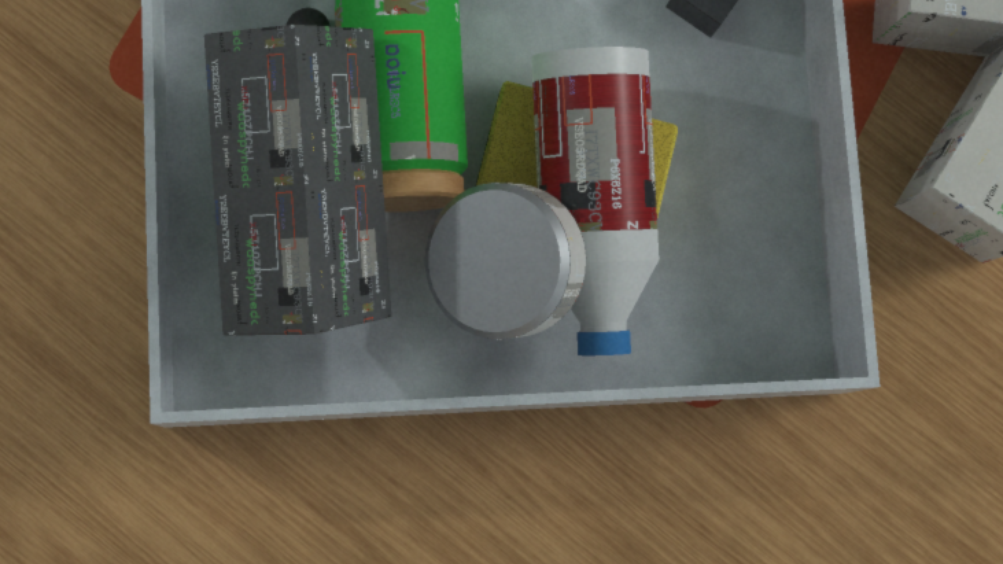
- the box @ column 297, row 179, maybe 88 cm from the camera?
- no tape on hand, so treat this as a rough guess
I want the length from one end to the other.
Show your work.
Depth: about 96.7 cm
Endpoints: (288, 25), (307, 334)
Apparent size = sqrt((307 - 288)^2 + (334 - 25)^2) = 310 px
Focal length: about 1860 px
Actual size = depth * apparent size / focal length = 96.7 * 310 / 1860 = 16.1 cm
